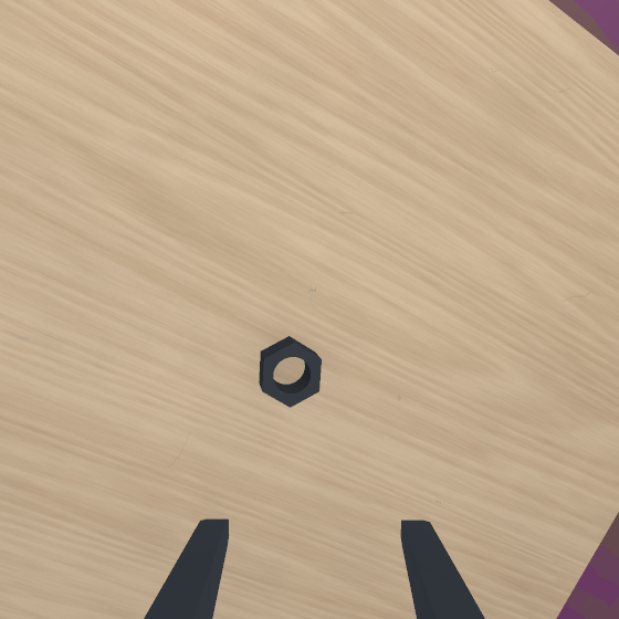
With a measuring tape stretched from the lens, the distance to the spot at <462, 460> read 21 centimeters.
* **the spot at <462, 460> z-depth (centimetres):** 21
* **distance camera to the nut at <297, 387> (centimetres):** 18
